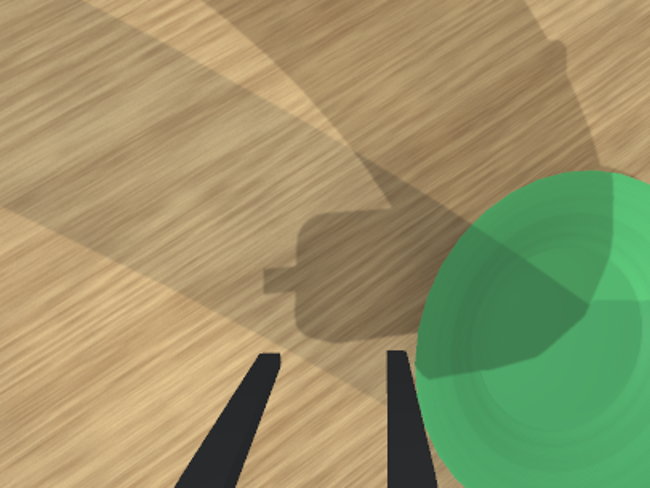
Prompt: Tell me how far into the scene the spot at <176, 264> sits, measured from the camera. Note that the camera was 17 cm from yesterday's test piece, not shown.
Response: About 17.7 cm from the camera.

